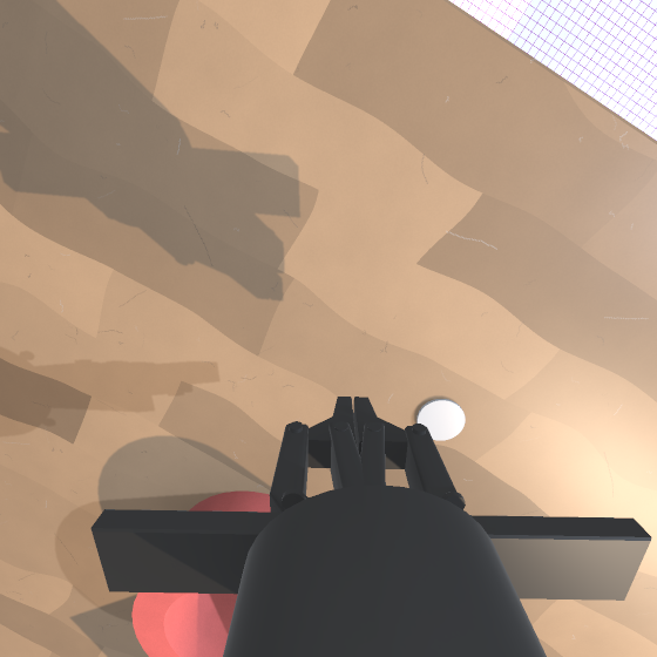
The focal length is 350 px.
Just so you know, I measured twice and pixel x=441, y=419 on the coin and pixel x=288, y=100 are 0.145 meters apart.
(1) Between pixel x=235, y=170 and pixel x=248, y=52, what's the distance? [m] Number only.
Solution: 0.039
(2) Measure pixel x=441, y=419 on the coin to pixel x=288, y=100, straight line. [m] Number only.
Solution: 0.145
